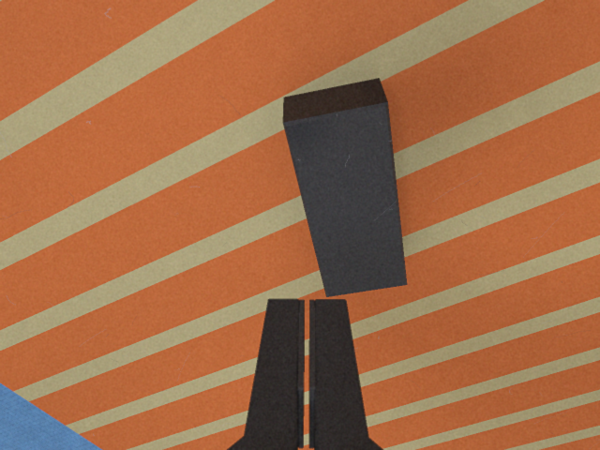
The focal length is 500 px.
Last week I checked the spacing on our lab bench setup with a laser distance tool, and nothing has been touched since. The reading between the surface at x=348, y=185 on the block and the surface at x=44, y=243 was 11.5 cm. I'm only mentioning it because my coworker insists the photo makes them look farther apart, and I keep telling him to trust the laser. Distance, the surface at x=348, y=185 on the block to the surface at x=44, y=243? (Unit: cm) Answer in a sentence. You said it's 11.5 cm.
